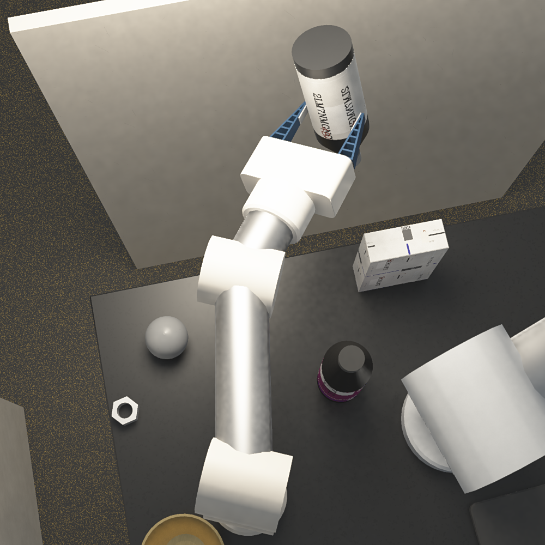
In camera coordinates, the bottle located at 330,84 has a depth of 41.1 in.
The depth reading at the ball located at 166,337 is 47.7 in.
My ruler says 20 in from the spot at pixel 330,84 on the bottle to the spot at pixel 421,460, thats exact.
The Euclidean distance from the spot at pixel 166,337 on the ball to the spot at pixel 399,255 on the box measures 12.5 in.
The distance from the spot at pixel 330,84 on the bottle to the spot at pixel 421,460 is 20 in.
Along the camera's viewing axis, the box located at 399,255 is 44.8 in out.
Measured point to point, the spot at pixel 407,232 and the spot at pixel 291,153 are 7.2 in apart.
